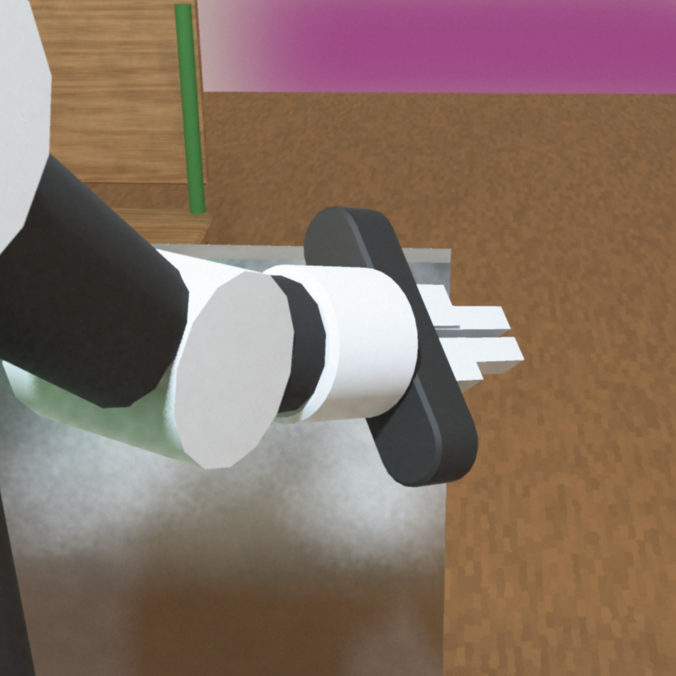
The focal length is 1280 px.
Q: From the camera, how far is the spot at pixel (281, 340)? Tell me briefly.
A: About 0.525m from the camera.
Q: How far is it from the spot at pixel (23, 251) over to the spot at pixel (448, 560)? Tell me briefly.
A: Looks like 1.794m.
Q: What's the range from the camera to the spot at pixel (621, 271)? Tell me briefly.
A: Looks like 3.138m.
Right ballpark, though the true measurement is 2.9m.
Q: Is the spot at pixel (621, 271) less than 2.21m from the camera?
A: no
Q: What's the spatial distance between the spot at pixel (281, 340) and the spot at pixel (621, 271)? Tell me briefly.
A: Straight line: 2.509m.
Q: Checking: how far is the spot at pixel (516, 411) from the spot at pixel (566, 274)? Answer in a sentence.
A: I get 0.662m.
